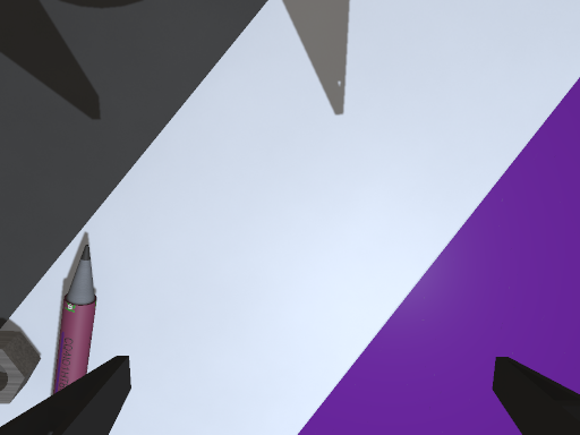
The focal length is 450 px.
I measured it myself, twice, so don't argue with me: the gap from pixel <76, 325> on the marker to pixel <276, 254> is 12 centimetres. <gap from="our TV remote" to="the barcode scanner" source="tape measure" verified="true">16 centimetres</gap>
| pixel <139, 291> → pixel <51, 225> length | 6.1 centimetres |
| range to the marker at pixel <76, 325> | 25.2 centimetres |
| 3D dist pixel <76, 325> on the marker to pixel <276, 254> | 12 centimetres |
